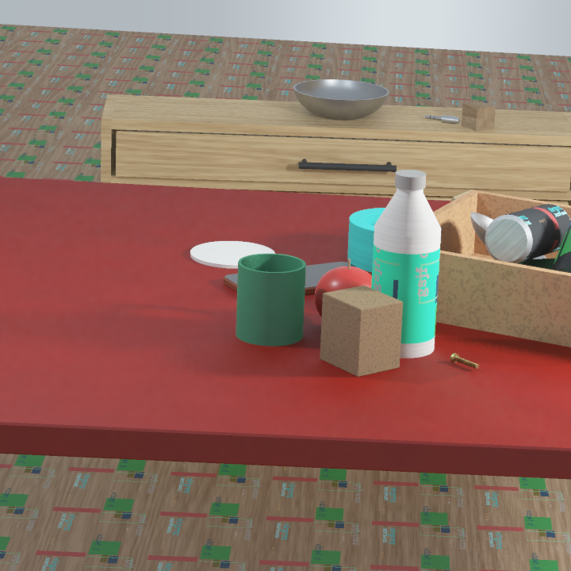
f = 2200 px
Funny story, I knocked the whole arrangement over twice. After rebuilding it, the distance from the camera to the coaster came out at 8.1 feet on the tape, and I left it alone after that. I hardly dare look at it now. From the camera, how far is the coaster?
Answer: 8.1 feet
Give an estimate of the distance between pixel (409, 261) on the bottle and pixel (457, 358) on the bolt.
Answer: 0.4 feet
